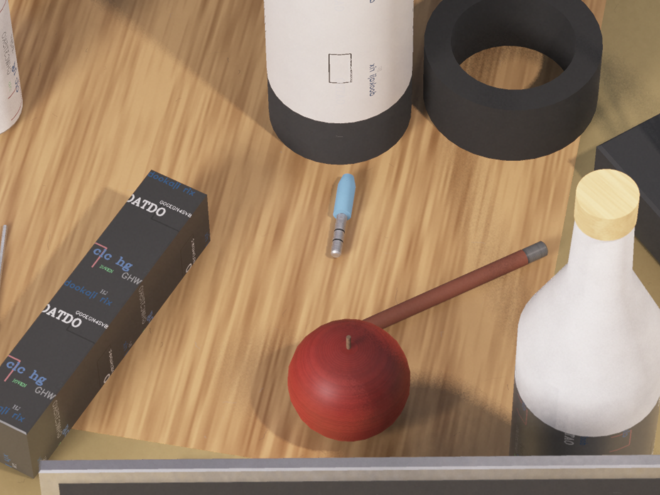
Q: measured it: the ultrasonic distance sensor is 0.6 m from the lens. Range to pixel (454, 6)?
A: around 1.8 m
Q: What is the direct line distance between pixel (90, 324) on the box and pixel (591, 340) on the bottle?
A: around 0.3 m
